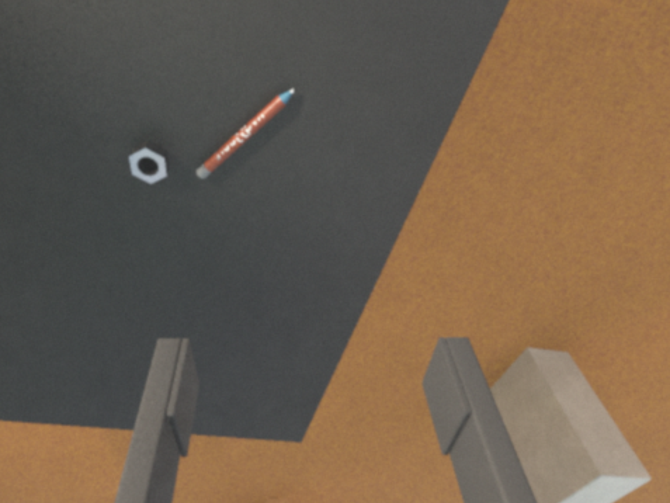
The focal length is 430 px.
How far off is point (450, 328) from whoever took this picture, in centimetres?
182.1 cm
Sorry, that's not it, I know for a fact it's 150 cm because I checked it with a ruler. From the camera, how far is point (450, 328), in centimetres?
150 cm
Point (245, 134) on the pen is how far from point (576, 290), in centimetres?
140.8 cm
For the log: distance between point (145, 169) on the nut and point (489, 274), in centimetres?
120.3 cm
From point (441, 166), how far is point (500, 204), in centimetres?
21.6 cm
